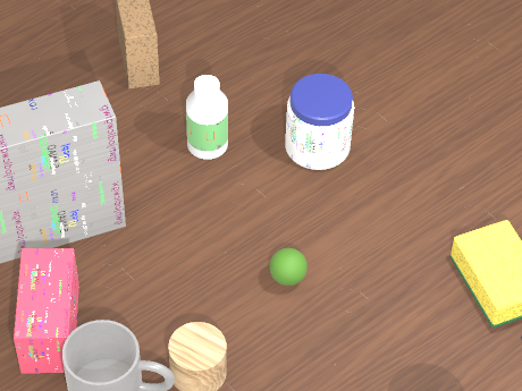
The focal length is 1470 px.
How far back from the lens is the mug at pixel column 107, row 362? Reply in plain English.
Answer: The camera sees the mug at pixel column 107, row 362 at a depth of 1.6 m.
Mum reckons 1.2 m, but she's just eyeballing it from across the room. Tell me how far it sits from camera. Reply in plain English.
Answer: The distance from the camera to the mug at pixel column 107, row 362 is 1.6 m.
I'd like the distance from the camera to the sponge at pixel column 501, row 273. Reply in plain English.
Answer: The camera is separated from the sponge at pixel column 501, row 273 by 1.6 m.
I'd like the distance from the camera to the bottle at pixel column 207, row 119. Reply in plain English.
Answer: Along the camera's viewing axis, the bottle at pixel column 207, row 119 is 1.7 m out.
